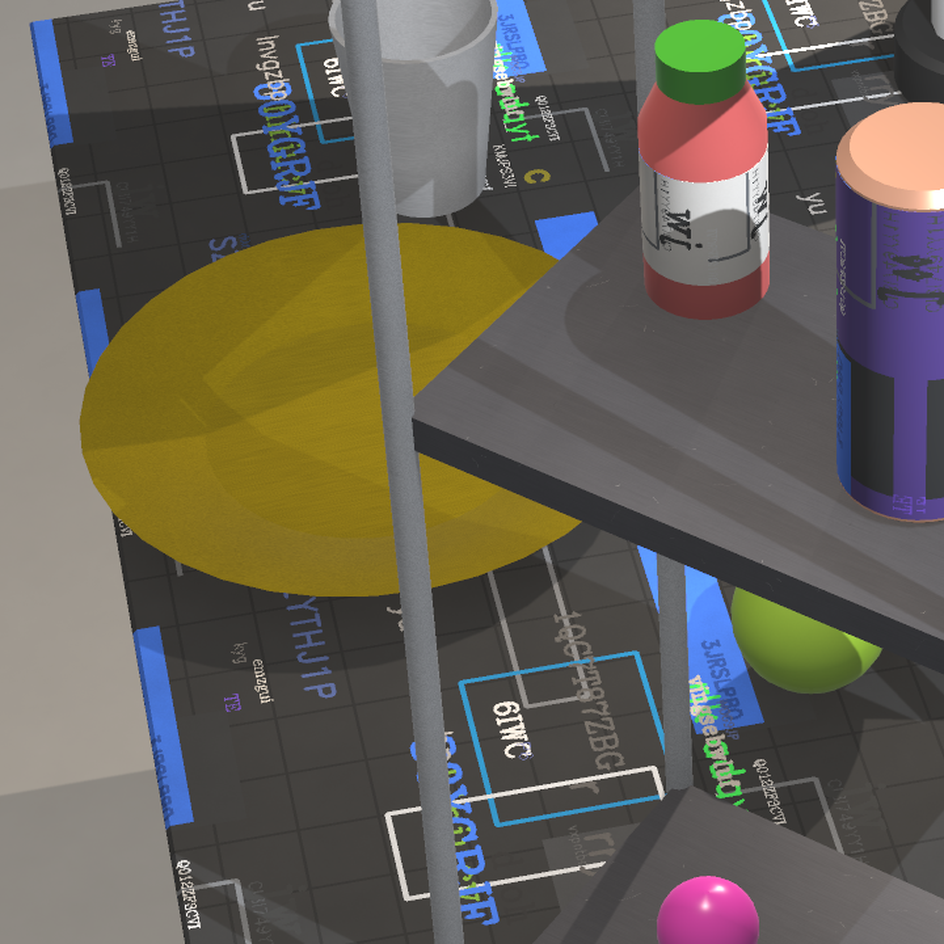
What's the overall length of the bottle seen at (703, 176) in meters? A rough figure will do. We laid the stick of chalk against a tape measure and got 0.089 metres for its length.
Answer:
0.1 metres.
